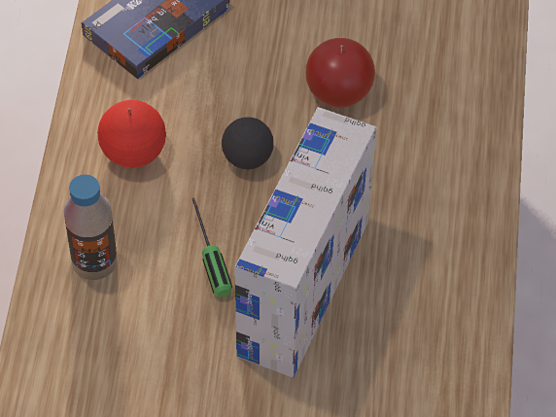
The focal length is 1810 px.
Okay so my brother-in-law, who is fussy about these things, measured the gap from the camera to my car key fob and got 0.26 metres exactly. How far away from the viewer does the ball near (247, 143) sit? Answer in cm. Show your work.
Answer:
Real size ≈ 5.5 cm
Opposite edges: (222, 142), (273, 142)
Size in pixels = 273 − 222 = 51 px
Distance = focal length × real size ÷ size in pixels = 1810 × 5.5 ÷ 51 = 195.2 cm
